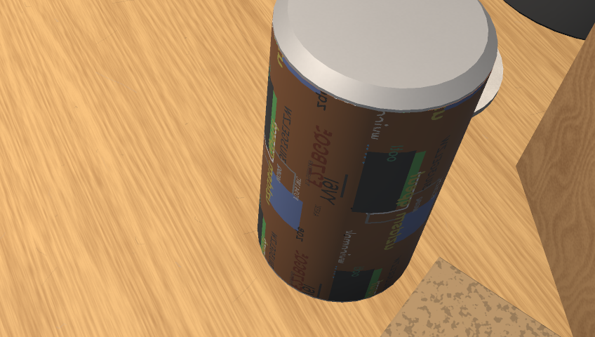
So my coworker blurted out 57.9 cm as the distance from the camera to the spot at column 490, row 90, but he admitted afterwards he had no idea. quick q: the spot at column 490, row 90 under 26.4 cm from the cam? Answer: nope
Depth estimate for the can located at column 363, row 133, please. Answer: That's 19.3 cm.
